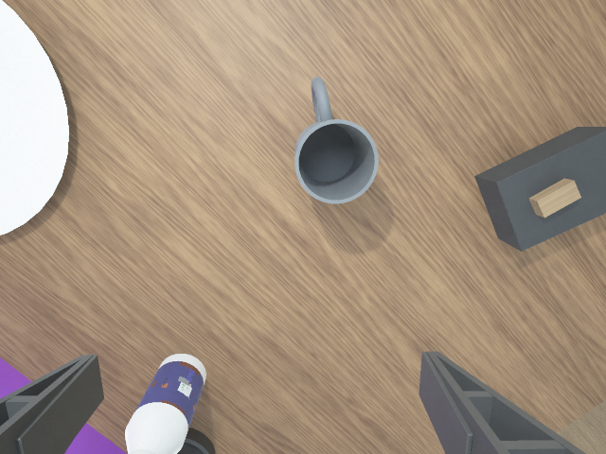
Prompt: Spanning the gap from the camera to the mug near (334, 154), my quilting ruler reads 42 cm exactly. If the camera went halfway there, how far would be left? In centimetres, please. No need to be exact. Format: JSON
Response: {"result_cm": 21}

